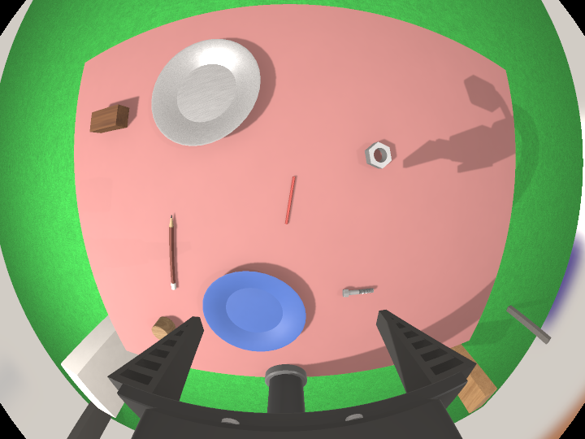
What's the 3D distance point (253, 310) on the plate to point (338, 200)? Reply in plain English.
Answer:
Measured point to point, point (253, 310) on the plate and point (338, 200) are 22.3 cm apart.
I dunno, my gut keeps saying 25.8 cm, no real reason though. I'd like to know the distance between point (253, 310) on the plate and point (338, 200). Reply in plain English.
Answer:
From point (253, 310) on the plate to point (338, 200) it is 22.3 cm.
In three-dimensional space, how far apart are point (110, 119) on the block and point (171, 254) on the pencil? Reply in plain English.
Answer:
A string stretched from point (110, 119) on the block to point (171, 254) on the pencil would measure 24.6 cm.
